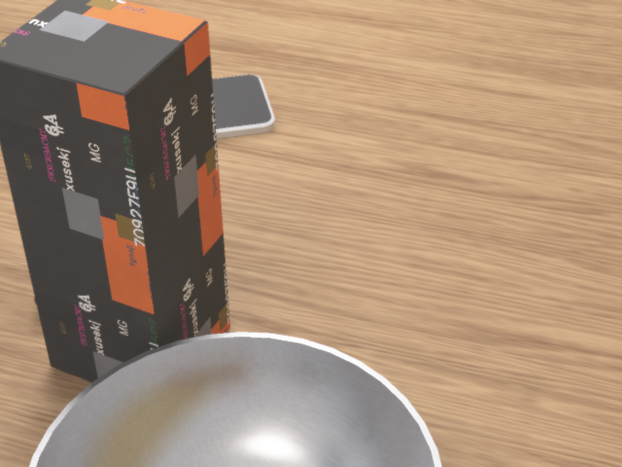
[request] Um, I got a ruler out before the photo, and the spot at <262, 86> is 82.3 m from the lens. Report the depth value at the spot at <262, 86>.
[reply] 82.3 m can't be right. It looks like about 82.3 cm.
